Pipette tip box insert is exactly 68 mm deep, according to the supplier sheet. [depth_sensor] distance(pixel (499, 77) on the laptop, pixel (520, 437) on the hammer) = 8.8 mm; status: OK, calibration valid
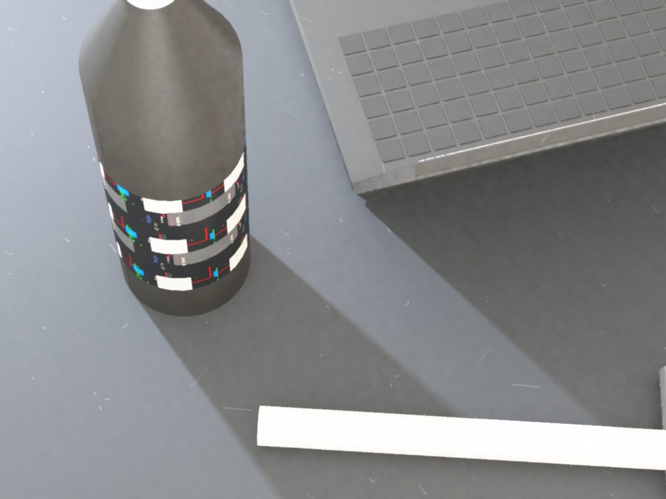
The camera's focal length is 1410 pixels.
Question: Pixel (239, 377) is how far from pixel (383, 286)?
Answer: approximately 117 mm

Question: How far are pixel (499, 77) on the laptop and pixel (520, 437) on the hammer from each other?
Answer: 8.8 mm can't be right. It looks like about 281 mm.

